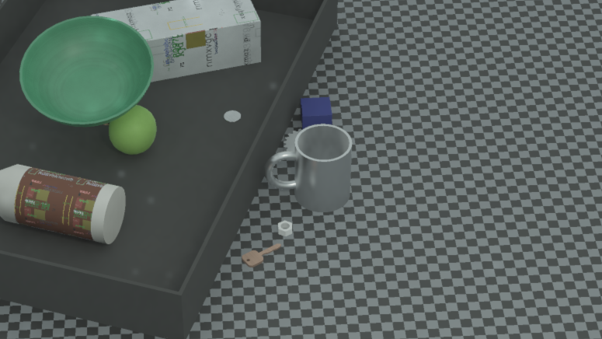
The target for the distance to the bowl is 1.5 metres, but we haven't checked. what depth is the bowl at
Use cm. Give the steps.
True span ≈ 15.9 cm
Edge pixels: (19, 71), (152, 71)
Span in pixels = 152 - 19 = 133 px
Focal length ≈ 1550 px
Depth = focal length × true span / span in pixels = 1550 × 15.9 / 133 = 185.3 cm
